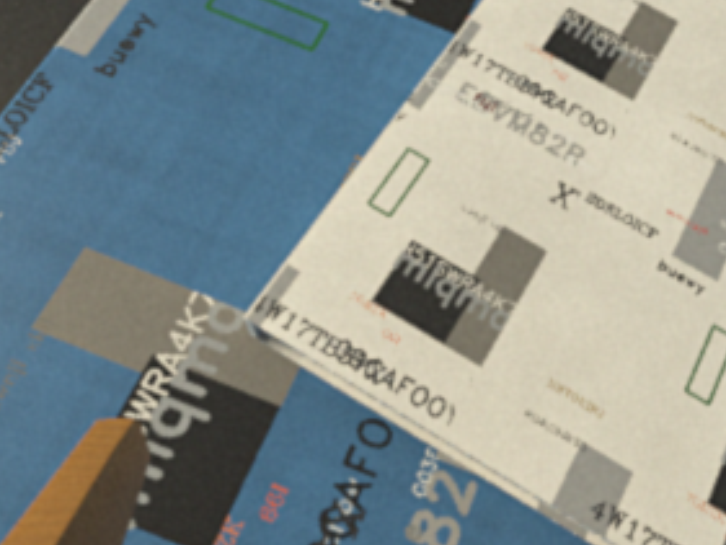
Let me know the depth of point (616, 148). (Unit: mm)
About 192 millimeters

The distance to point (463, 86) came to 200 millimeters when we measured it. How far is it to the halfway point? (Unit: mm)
100 millimeters

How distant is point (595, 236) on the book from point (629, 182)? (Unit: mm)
About 20 millimeters

